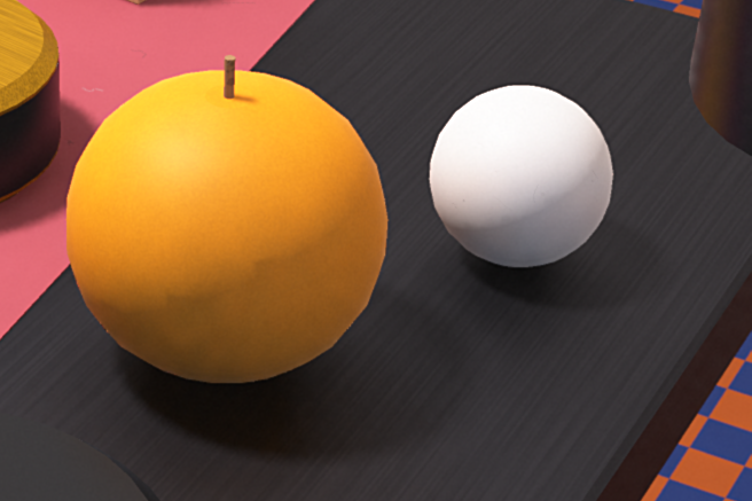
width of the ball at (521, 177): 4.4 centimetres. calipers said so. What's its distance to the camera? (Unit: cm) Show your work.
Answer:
Physical size ≈ 4.4 cm (as stated)
Opposite edges: (430, 176), (612, 176)
Size in the image = 612 − 430 = 182 px
Focal length ≈ 2360 px
Distance from the camera = focal length × physical size ÷ size in the image = 2360 × 4.4 ÷ 182 = 57.1 cm
